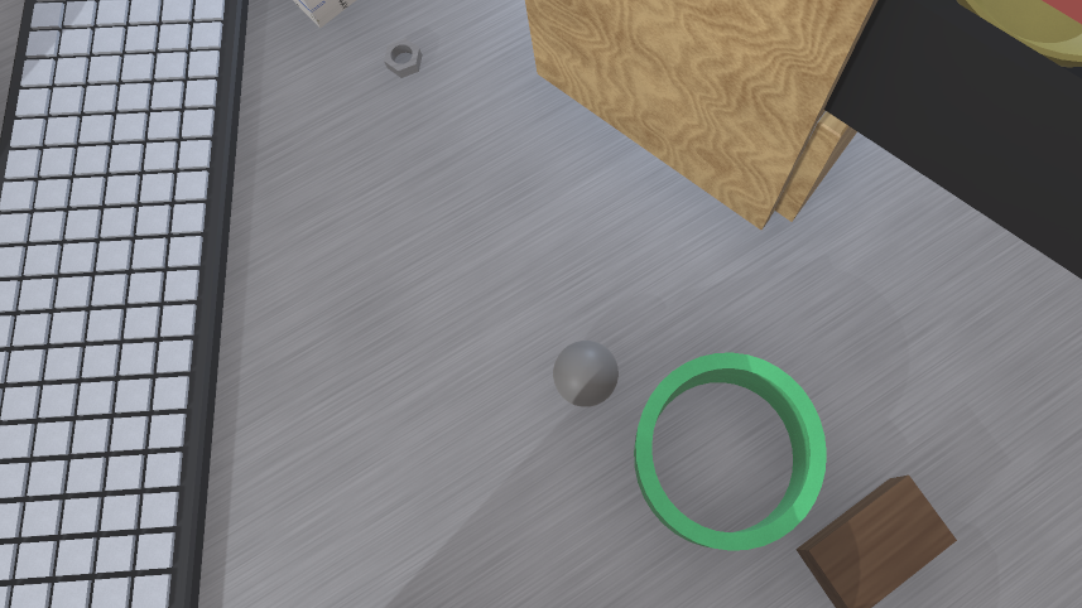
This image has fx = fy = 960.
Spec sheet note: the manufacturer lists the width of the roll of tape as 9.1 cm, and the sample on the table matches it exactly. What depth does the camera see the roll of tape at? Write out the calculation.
True size ≈ 9.1 cm, as given
Edge pixels: (635, 437), (824, 464)
Apparent size = √((824 − 635)² + (464 − 437)²) = 191 px
Distance = focal length × true size / apparent size = 960 × 9.1 / 191 = 45.7 cm
